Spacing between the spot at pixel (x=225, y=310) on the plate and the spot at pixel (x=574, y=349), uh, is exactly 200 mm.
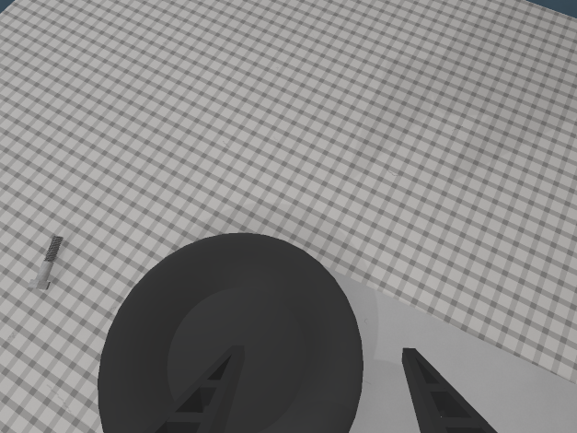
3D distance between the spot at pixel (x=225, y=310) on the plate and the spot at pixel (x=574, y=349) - 200 mm.
